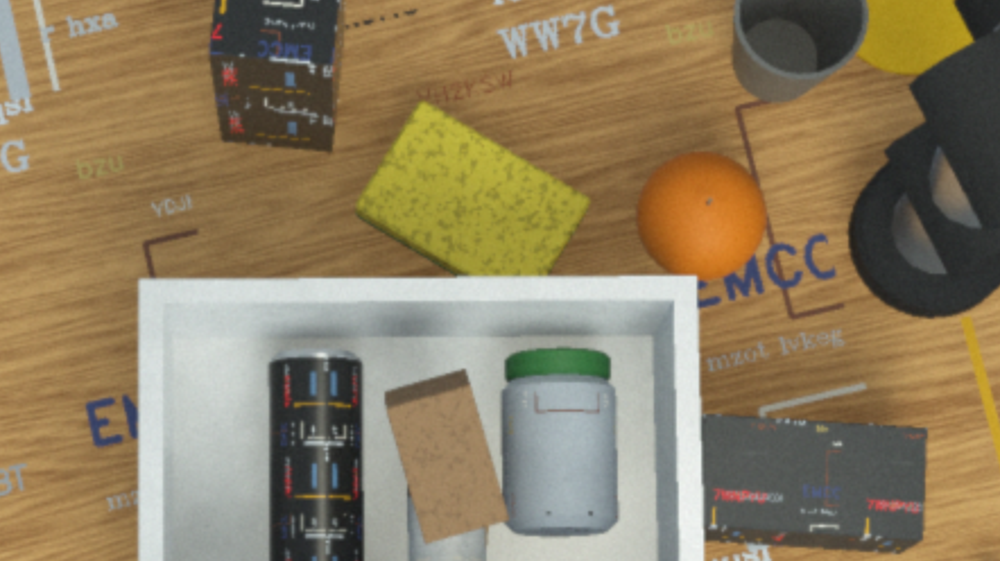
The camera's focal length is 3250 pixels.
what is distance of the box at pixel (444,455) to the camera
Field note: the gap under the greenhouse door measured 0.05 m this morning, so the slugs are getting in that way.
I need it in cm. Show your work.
True size ≈ 4.6 cm
Endpoints: (403, 468), (487, 444)
Size in the image = √((487 - 403)² + (468 - 444)²) = 87 px
Depth = focal length × true size / size in the image = 3250 × 4.6 / 87 = 171.8 cm
